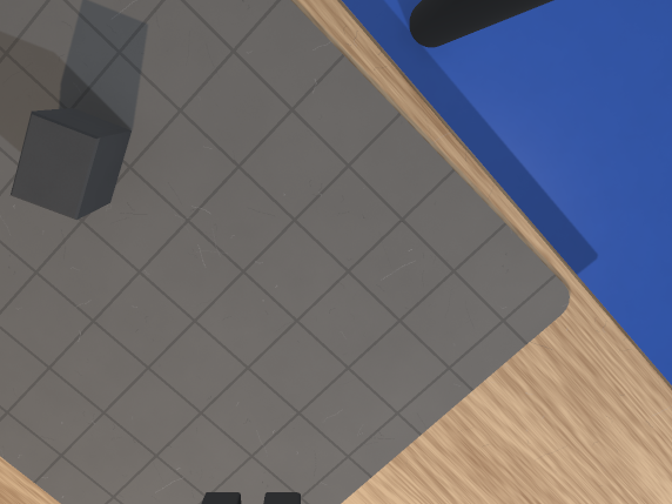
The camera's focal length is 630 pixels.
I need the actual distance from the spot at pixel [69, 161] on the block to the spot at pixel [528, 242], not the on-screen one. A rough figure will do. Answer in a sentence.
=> The straight-line distance between the spot at pixel [69, 161] on the block and the spot at pixel [528, 242] is 0.26 m.
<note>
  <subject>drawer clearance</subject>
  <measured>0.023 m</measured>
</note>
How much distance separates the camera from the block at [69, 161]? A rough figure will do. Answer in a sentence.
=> The range from the camera to the block at [69, 161] is 0.32 m.
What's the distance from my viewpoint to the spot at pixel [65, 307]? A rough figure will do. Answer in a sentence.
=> Measured from the camera, the spot at pixel [65, 307] is 0.39 m away.
